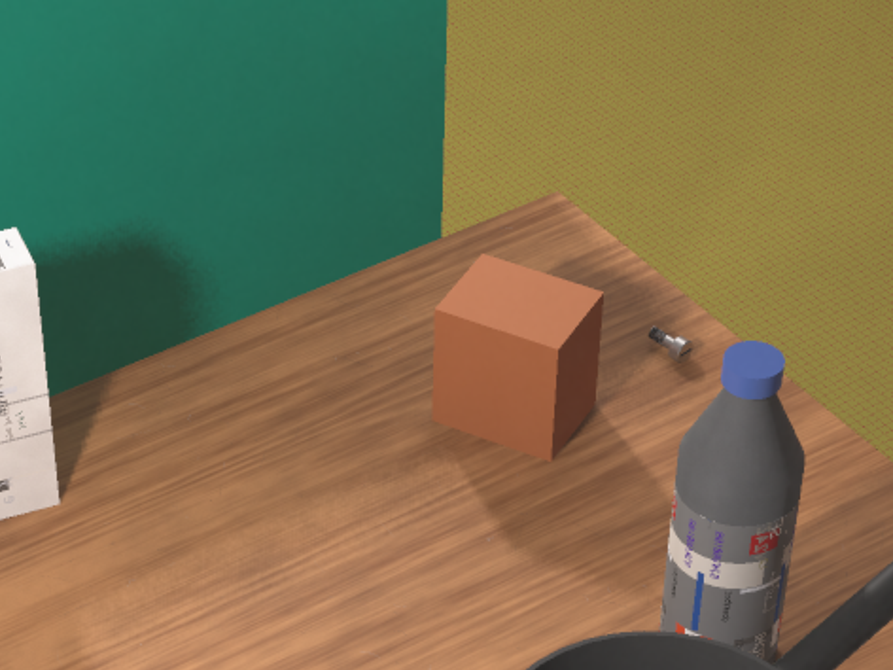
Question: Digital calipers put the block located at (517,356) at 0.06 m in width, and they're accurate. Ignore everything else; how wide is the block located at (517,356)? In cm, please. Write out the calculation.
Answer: Actual span = 6.0 cm (as stated)
So the width is 6.0 cm.
